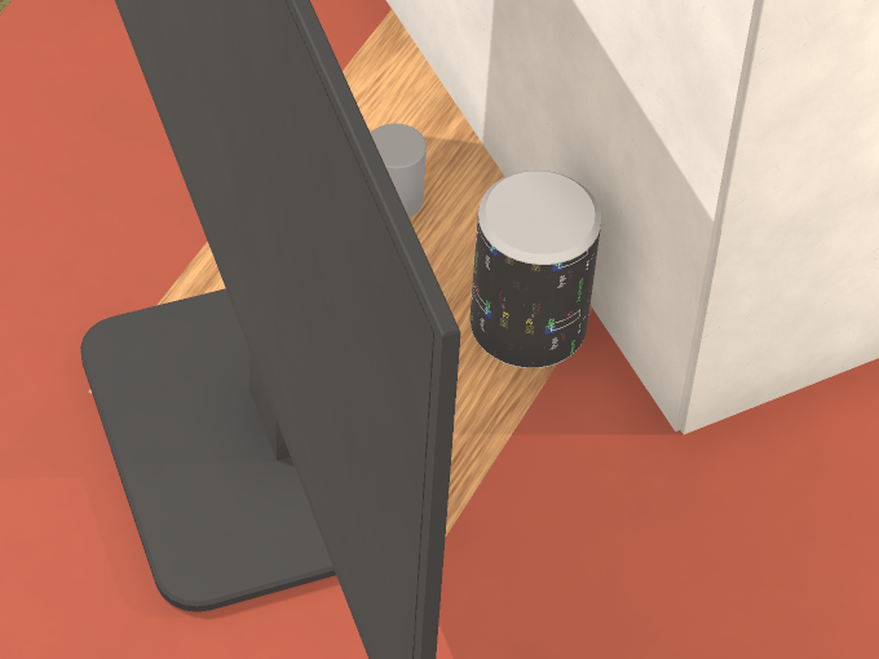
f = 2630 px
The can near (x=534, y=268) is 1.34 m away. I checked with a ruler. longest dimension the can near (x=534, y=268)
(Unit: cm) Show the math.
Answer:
Distance from the camera = 134.0 cm, as given
Endpoints: (521, 367), (545, 171)
Span in pixels = sqrt((545 - 521)**2 + (367 - 171)**2) = 197 px
Real span = distance from the camera * span in pixels / focal length = 134.0 * 197 / 2630 = 10.0 cm
